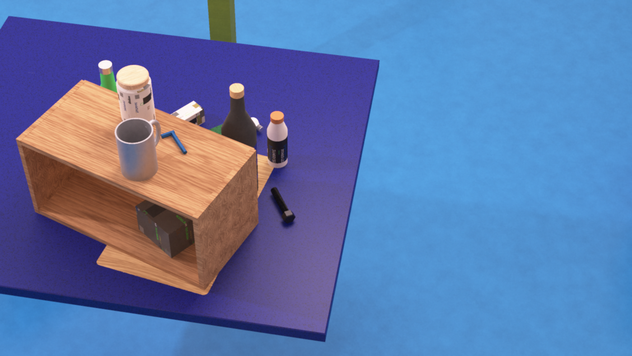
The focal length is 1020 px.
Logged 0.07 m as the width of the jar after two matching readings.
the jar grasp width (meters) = 0.07
